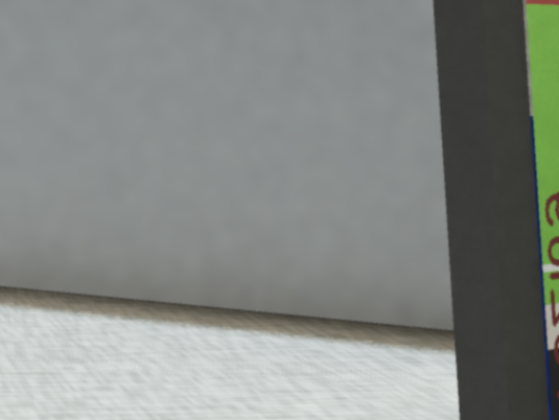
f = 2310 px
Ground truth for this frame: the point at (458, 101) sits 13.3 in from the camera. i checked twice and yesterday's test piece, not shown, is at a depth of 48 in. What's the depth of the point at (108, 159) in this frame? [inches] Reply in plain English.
28.1 in from the camera.
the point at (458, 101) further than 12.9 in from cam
Yes
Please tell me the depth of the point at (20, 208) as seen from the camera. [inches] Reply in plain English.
The depth is 29 in.
